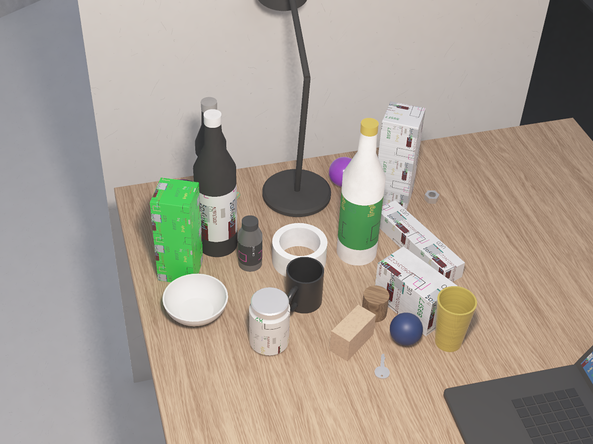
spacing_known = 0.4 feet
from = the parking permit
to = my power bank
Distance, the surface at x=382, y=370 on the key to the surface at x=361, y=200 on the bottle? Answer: They're about 1 foot apart.
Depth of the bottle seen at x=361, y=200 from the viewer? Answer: About 5.2 feet.
